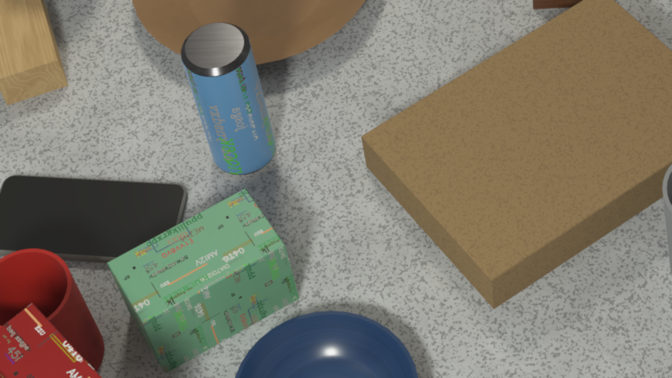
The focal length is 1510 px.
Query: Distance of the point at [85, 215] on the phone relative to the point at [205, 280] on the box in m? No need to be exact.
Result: 0.18
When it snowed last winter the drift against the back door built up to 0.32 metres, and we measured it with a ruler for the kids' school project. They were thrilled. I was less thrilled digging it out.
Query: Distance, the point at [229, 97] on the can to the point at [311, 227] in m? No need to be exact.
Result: 0.13
